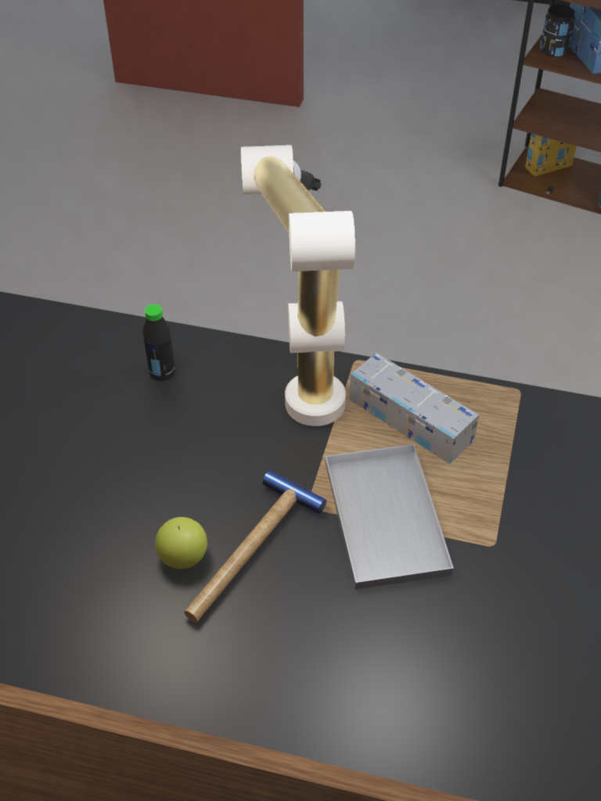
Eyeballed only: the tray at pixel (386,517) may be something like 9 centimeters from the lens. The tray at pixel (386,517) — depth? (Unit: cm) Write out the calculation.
Physical size ≈ 15.9 cm
Endpoints: (341, 527), (433, 505)
Size in pixels = √((433 - 341)² + (527 - 505)²) = 95 px
Focal length ≈ 1050 px
Depth = focal length · physical size / size in pixels = 1050 · 15.9 / 95 = 175.7 cm
